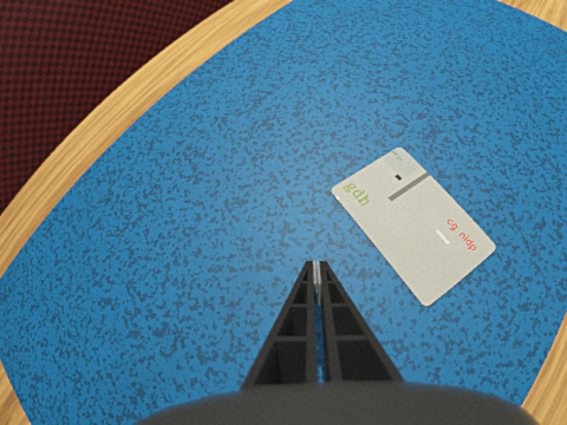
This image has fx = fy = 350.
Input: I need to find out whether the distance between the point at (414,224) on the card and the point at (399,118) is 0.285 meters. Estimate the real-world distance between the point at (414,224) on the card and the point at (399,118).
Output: about 0.079 meters
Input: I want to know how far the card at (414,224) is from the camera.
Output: about 0.178 meters
